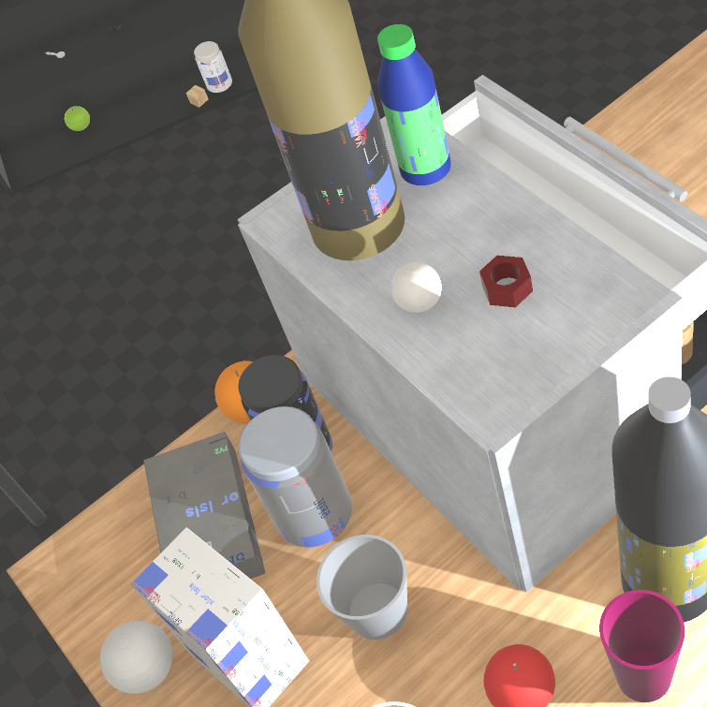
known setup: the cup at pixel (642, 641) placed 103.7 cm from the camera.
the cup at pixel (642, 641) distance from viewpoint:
103.7 cm
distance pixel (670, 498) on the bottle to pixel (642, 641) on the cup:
21.5 cm
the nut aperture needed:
4 cm
